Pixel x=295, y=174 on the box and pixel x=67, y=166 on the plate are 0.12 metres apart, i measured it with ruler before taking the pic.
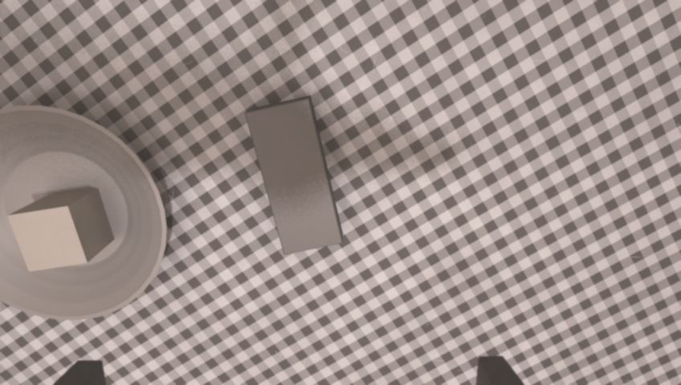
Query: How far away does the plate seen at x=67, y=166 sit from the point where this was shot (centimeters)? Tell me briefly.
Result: Depth: 24.5cm.
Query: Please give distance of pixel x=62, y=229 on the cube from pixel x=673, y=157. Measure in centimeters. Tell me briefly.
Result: Straight line: 30.9cm.
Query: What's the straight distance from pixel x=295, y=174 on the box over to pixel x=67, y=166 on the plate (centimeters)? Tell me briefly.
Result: Straight line: 12cm.
